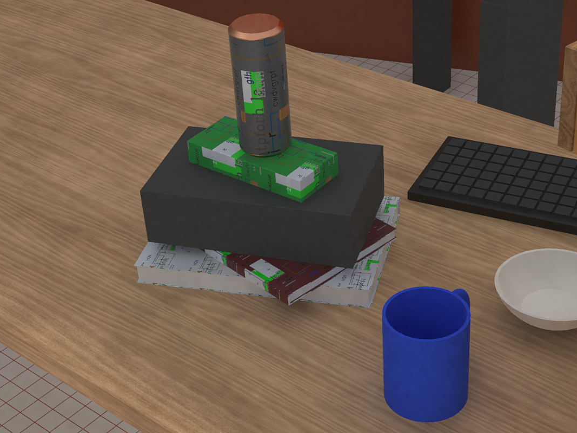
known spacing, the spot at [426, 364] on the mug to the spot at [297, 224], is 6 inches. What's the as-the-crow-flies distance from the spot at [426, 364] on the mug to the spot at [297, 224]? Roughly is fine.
6 inches
